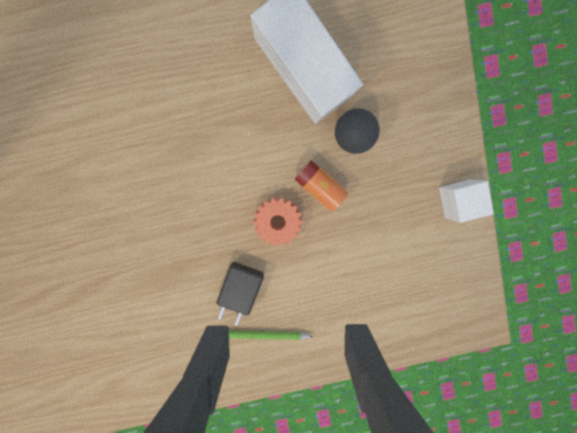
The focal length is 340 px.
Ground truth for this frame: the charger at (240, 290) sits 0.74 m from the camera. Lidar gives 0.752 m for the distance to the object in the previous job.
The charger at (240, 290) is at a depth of 0.74 m.
